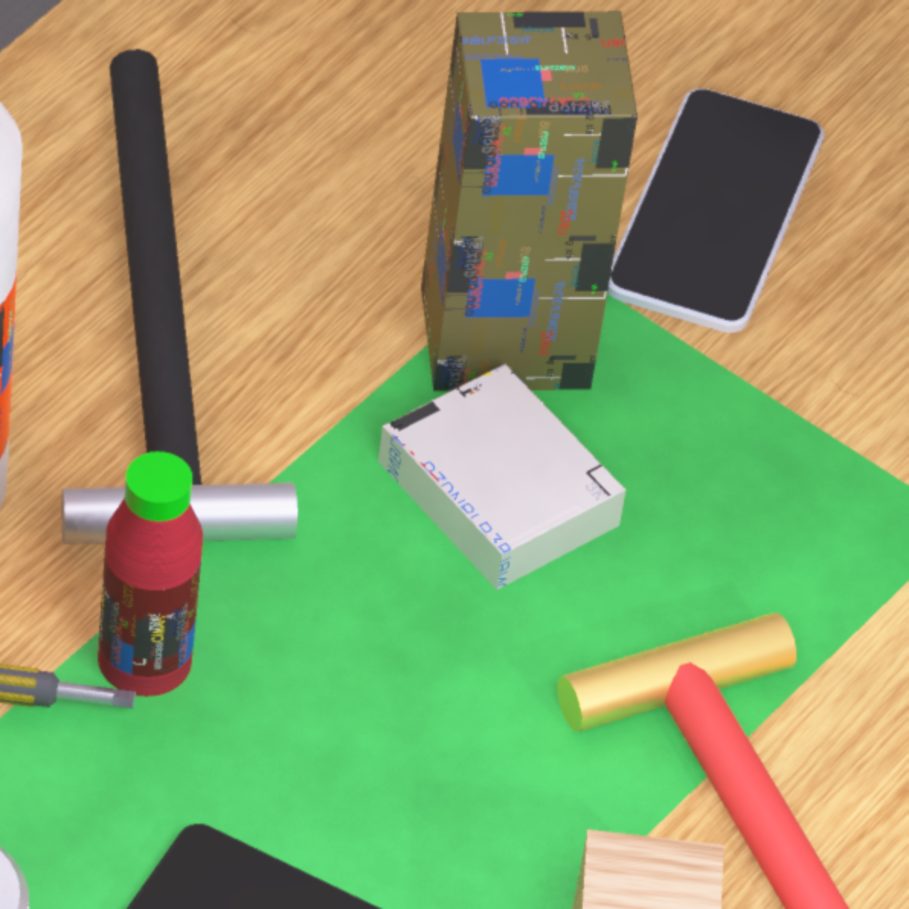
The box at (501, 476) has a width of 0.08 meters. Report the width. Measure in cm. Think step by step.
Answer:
Real size = 8.0 cm (your figure)
There's nothing to calculate: the width is 8.0 cm.
